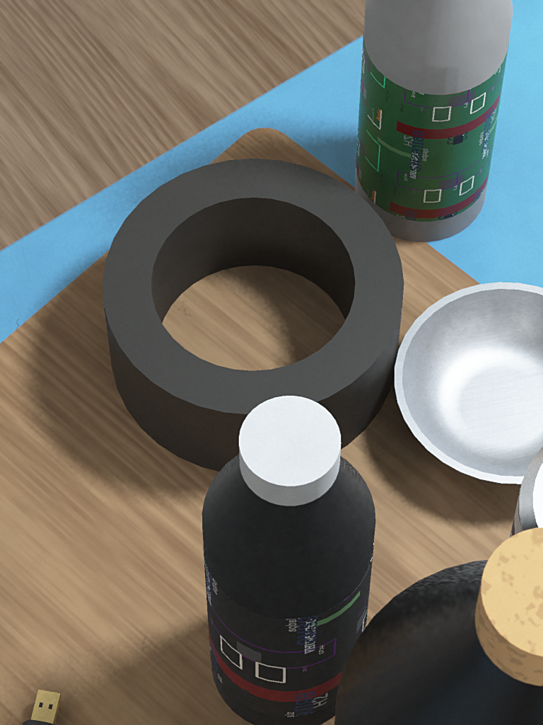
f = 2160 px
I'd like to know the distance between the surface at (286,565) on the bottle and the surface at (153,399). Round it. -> It comes to 0.15 meters.
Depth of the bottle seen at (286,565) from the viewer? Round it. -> Looks like 0.66 meters.
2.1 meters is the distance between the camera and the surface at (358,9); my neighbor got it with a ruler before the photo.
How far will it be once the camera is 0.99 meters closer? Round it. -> Going by the figure you gave, it's 1.11 meters.
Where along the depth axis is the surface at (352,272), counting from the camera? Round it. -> That's 0.8 meters.
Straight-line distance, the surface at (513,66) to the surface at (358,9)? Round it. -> I get 1.21 meters.
